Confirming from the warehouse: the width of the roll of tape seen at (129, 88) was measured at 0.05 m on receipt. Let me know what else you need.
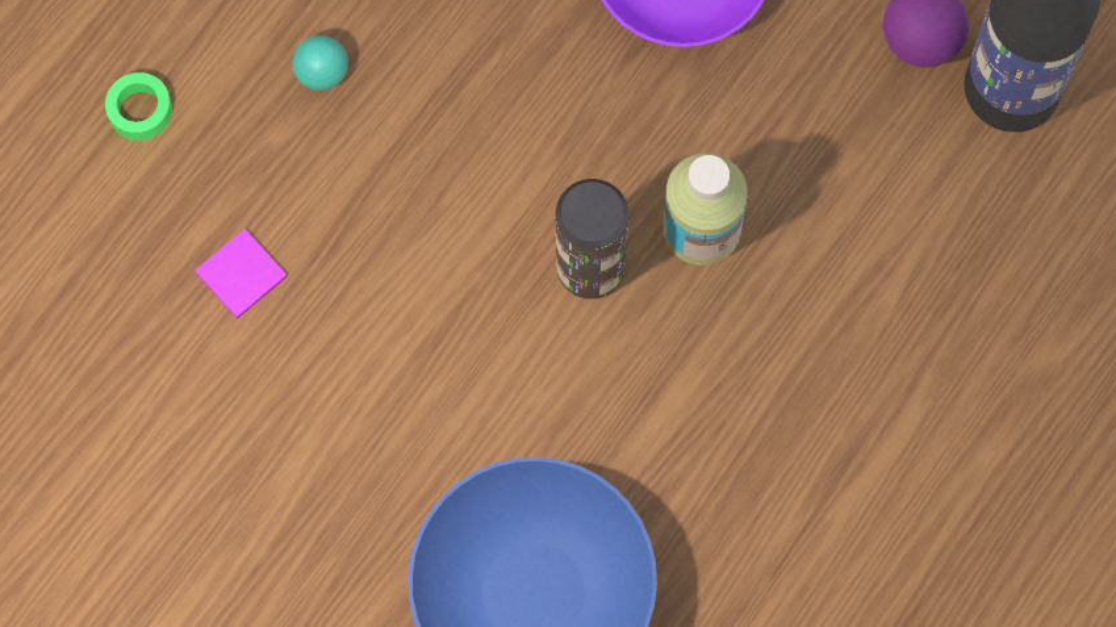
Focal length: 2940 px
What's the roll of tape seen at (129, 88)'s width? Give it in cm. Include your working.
Actual span ~ 5.0 cm, as given
So the width is 5.0 cm.
